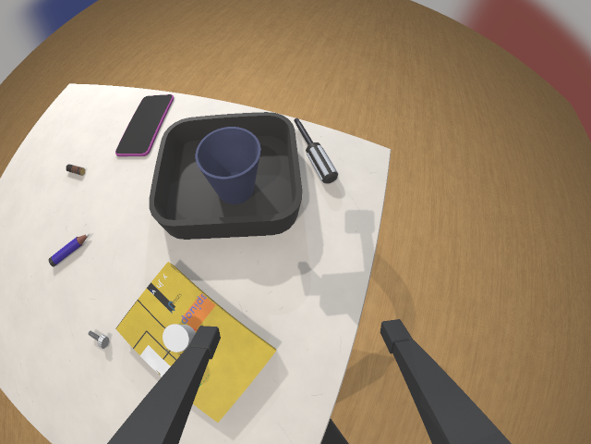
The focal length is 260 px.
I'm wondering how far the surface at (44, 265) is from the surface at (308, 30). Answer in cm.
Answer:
237.5 cm
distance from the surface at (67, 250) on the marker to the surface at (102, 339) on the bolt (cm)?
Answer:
15.5 cm
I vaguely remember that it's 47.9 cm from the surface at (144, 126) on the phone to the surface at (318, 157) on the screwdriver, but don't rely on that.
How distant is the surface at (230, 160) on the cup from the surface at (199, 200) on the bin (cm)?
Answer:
7.2 cm
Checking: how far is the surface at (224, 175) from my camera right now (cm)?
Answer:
37.1 cm
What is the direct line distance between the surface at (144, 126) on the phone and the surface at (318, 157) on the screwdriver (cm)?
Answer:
32.2 cm
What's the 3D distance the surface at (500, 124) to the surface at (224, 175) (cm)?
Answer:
239.4 cm
